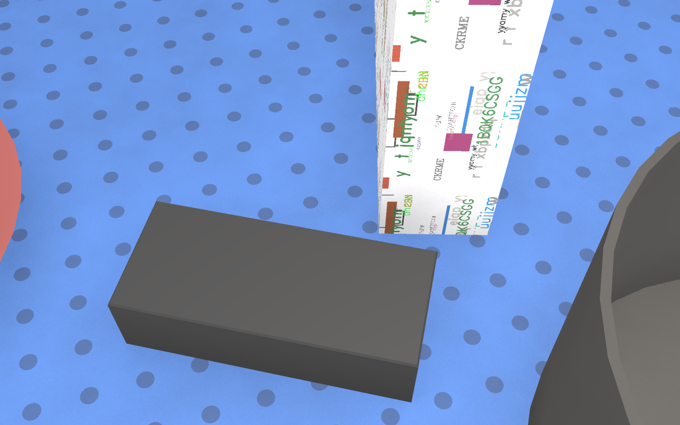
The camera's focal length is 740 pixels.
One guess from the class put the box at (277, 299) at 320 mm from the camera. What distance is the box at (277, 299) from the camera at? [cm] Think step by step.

Actual size ≈ 6.2 cm
Edges: (256, 369), (285, 224)
Size in pixels = √((285 - 256)² + (369 - 224)²) = 148 px
Distance = focal length · actual size / size in pixels = 740 · 6.2 / 148 = 31.0 cm
